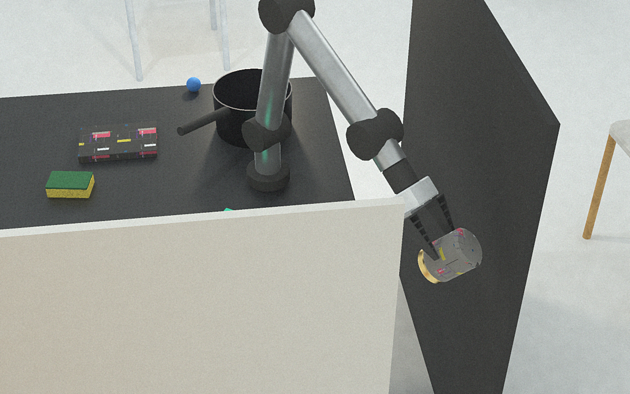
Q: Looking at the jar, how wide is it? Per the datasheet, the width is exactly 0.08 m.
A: 0.08 m.
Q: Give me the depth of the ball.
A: Approx. 2.38 m.
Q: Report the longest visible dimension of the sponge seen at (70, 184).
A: Approx. 0.11 m.
